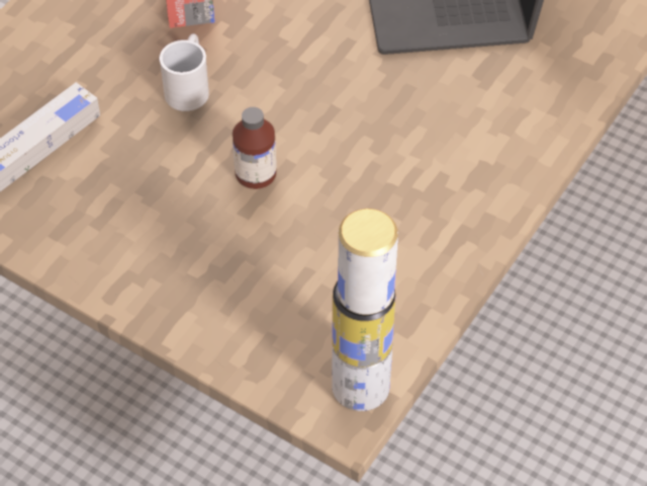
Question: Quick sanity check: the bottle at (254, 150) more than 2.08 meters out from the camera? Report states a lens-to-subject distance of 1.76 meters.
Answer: Nope.

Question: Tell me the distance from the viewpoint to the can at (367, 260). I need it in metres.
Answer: 1.42 meters.

